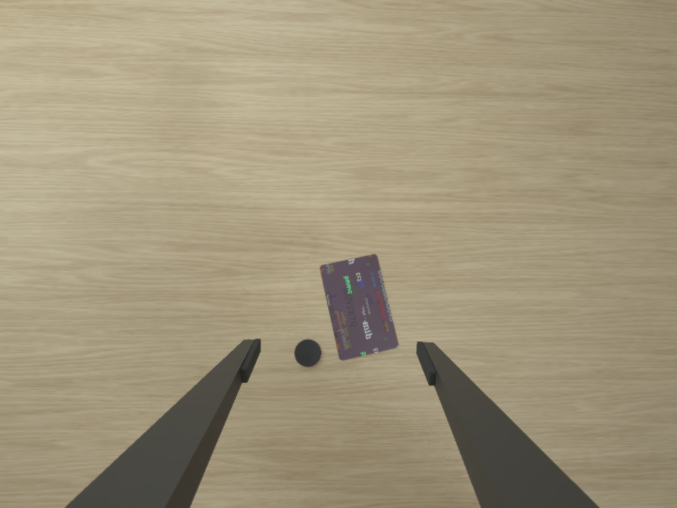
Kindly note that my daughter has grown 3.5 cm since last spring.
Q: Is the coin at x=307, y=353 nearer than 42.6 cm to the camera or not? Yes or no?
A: yes
